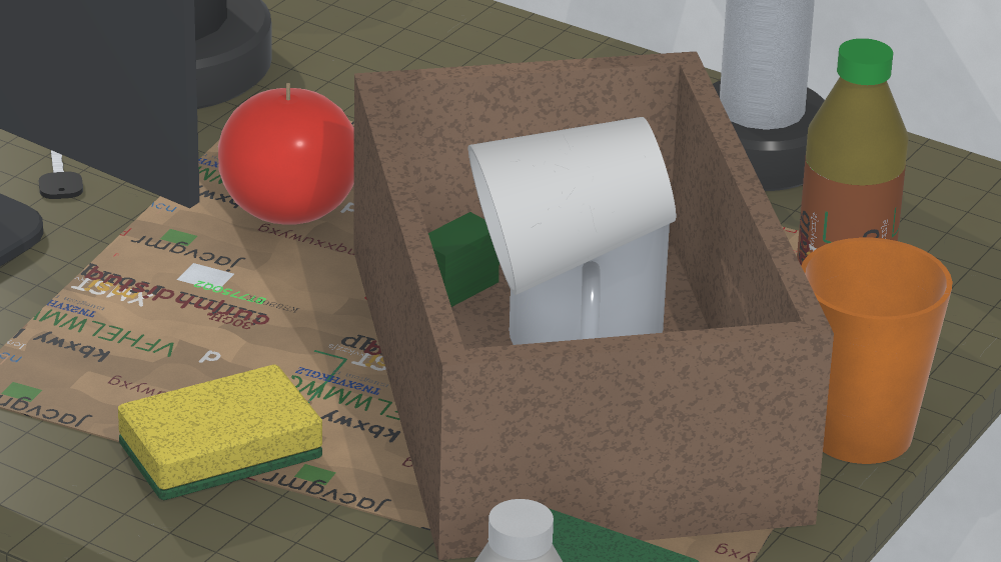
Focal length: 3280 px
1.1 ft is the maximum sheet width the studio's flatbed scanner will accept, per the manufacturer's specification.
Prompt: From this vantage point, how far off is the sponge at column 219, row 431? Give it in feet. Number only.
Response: 5.7

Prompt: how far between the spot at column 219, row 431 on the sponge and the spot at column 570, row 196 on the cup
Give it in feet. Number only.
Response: 0.7

